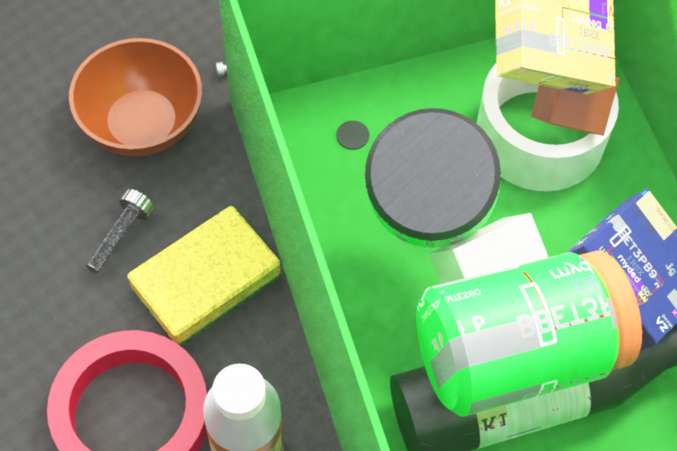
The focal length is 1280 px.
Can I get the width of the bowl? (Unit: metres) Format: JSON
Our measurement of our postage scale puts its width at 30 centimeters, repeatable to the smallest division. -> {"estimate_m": 0.095}
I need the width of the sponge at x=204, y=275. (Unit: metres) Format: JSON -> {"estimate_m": 0.061}
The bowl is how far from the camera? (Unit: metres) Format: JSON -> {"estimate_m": 0.968}
